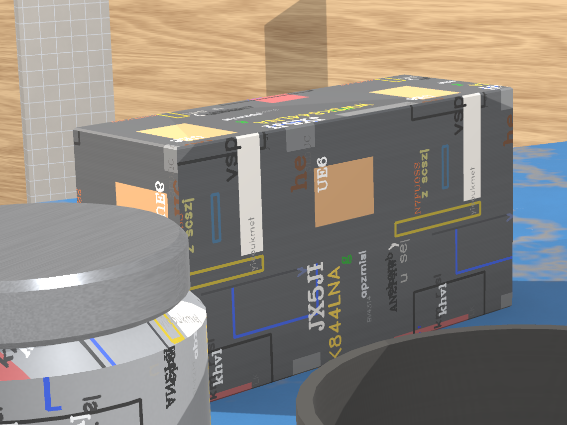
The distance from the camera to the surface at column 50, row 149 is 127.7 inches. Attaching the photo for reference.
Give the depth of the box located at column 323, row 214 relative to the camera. The camera sees the box located at column 323, row 214 at a depth of 22.5 inches.
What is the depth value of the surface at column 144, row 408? The distance between the lens and the surface at column 144, row 408 is 13.4 inches.
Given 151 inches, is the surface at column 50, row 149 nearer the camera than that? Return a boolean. true
